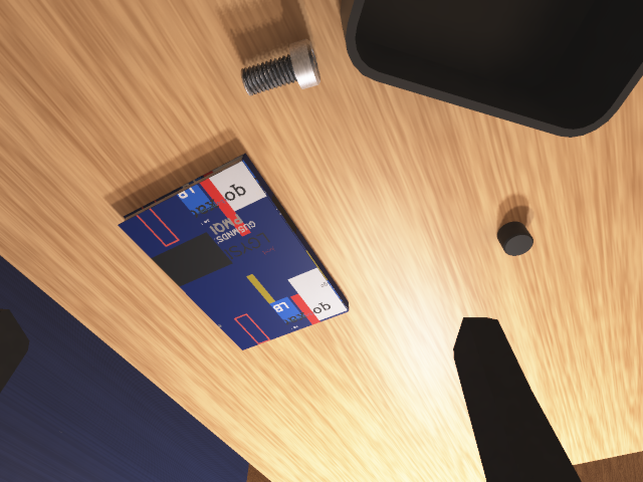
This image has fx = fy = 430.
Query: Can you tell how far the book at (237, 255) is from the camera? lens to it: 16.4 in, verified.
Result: 16.4 in
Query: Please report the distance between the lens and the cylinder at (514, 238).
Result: 15.6 in
